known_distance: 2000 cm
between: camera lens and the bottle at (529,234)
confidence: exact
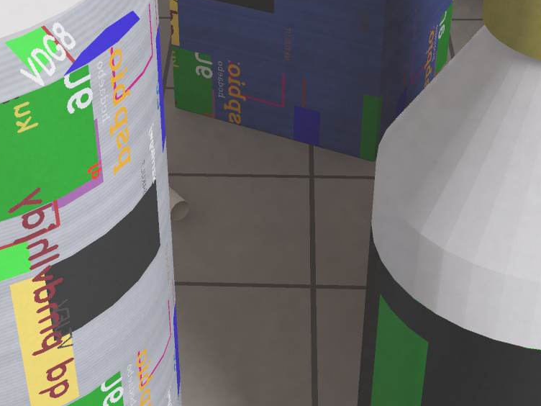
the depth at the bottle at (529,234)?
About 17.3 cm, going by the photo. Is 2000 cm a typo?
